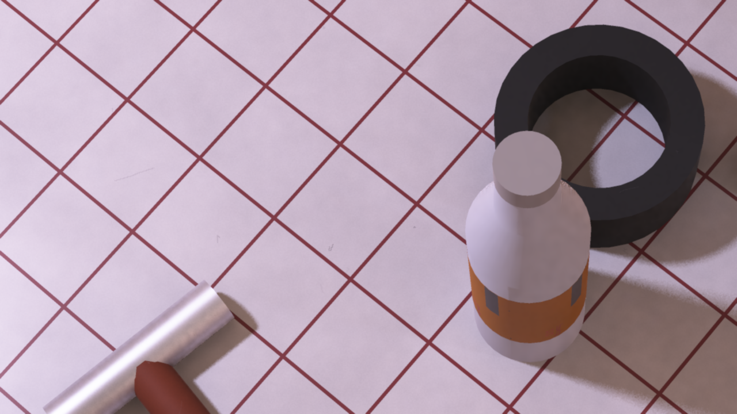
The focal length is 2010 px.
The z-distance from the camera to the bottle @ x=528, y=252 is 93 centimetres.
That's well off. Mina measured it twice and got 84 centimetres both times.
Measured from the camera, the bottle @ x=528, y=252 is 84 centimetres away.
